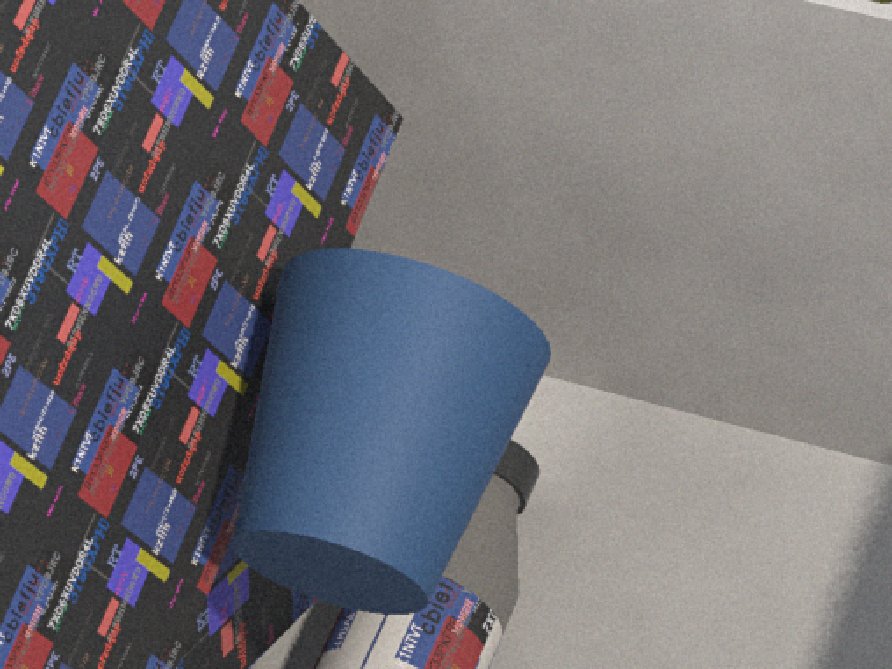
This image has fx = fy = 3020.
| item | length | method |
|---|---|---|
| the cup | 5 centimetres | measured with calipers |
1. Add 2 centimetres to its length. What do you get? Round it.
7 centimetres
